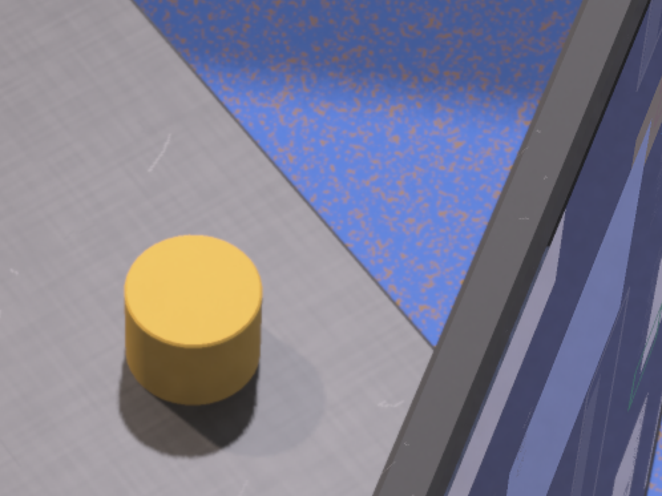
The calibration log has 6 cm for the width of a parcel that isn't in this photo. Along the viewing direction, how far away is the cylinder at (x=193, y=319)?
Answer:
About 102.1 cm
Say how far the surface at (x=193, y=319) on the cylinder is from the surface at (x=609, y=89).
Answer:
About 47.2 cm
